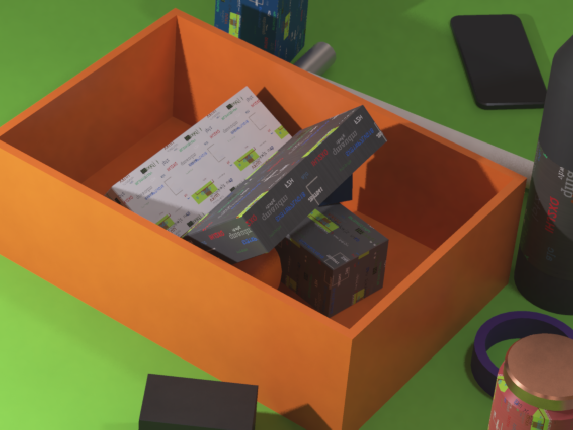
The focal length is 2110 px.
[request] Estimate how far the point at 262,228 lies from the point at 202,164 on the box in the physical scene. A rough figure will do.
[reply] Close to 0.2 m.
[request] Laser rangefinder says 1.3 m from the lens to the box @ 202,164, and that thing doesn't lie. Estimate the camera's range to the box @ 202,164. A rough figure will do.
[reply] That's given as 1.3 m.
